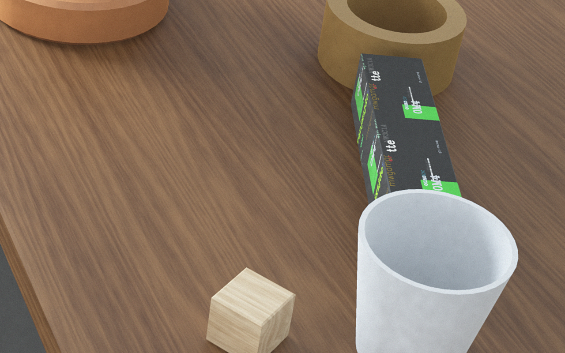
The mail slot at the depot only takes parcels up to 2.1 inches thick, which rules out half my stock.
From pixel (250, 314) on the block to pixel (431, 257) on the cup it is 4.3 inches.
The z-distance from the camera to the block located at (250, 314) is 22.6 inches.
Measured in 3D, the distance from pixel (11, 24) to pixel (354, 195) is 11.6 inches.
